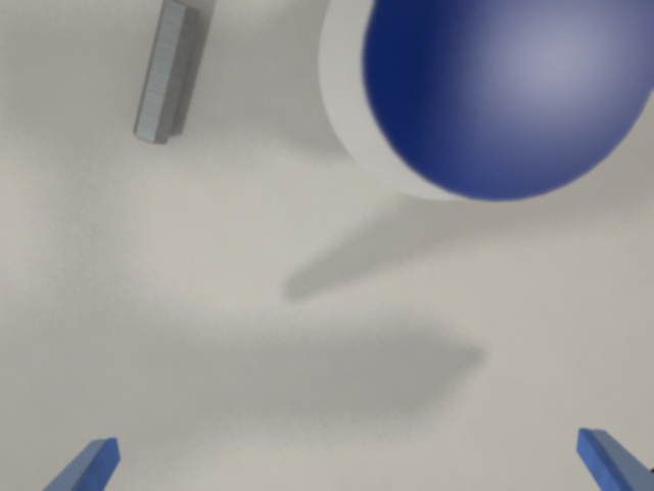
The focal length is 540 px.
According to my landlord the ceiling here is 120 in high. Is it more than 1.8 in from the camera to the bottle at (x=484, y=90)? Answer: yes
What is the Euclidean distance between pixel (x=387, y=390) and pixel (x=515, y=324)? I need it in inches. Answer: 1.8 in
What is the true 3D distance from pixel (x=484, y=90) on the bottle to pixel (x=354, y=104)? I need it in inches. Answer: 0.9 in
